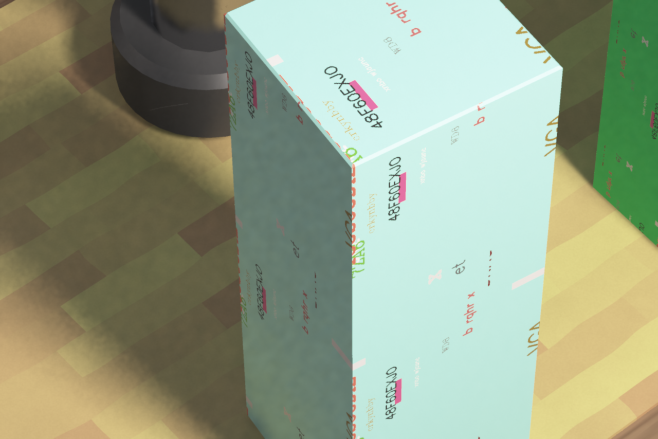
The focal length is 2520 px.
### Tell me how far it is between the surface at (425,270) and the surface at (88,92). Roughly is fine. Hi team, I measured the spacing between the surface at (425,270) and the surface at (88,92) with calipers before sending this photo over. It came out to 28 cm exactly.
It's 28 cm.

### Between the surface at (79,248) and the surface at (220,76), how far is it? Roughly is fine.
It comes to 8 cm.

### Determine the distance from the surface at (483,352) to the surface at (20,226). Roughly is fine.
Straight line: 22 cm.

